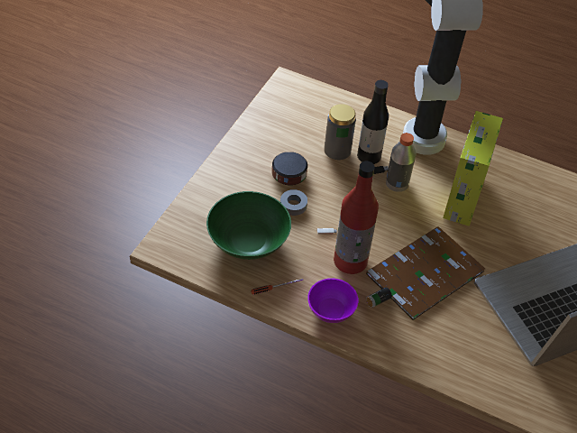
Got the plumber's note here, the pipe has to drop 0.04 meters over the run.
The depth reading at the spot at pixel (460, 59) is 3.5 meters.
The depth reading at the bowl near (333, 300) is 1.84 meters.
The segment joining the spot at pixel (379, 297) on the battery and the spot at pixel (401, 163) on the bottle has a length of 0.34 meters.
